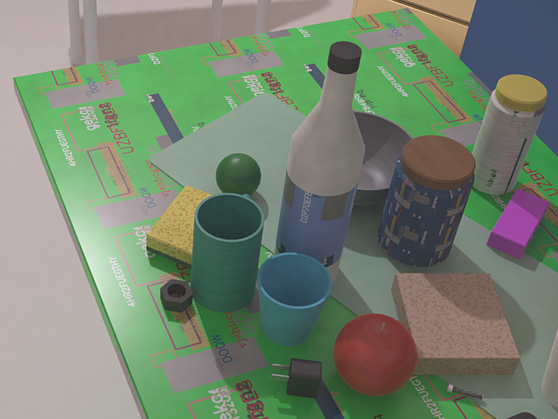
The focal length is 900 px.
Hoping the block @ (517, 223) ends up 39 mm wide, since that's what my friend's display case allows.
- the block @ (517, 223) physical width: 43 mm
